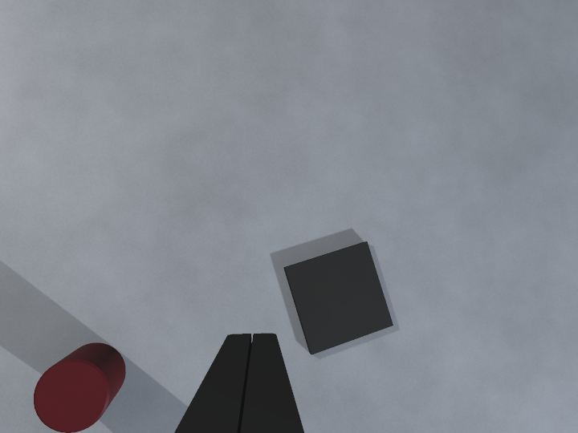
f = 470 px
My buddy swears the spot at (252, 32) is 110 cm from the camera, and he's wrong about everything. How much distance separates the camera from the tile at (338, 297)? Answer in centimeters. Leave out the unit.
25.6
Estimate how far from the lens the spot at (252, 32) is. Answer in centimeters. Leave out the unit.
26.8
